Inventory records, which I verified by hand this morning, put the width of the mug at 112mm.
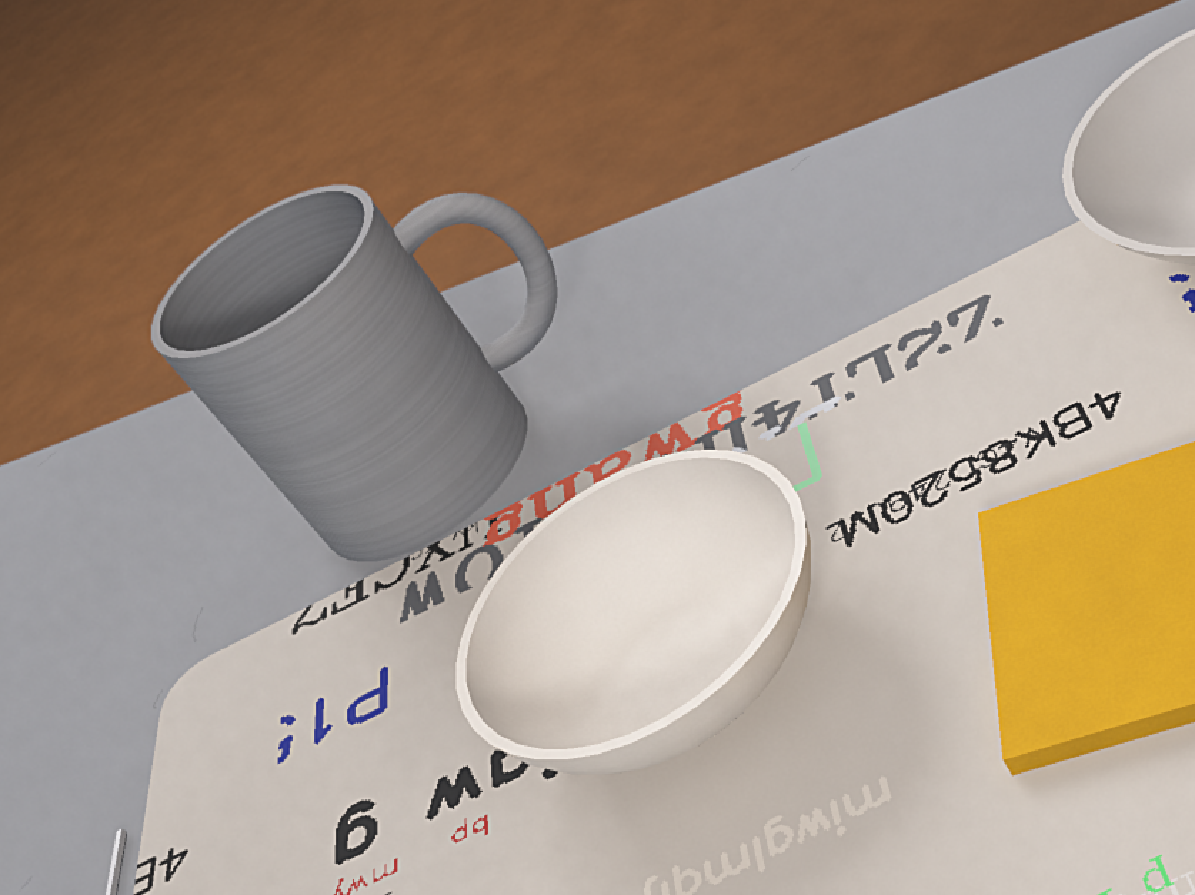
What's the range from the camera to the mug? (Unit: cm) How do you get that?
Real size = 11.2 cm (given)
Opposite edges: (253, 457), (525, 218)
Size in the image = sqrt((525 - 253)^2 + (457 - 218)^2) = 362 px
Focal length ≈ 1860 px
Distance = focal length * real size / size in the image = 1860 * 11.2 / 362 = 57.5 cm
